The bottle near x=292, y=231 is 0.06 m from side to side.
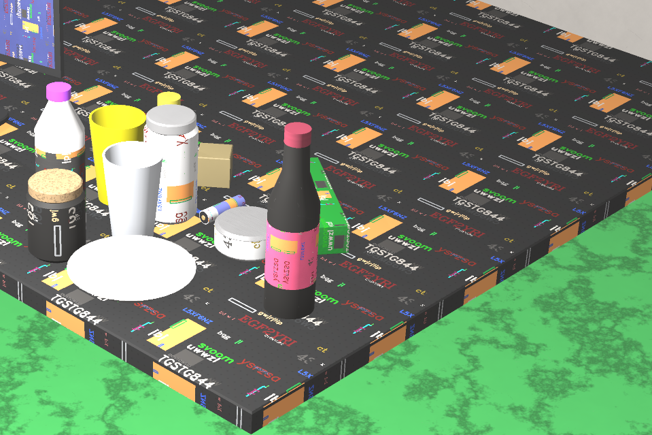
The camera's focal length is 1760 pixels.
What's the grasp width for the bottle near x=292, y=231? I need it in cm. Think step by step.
Real size = 6.0 cm (as stated)
So the width is 6.0 cm.
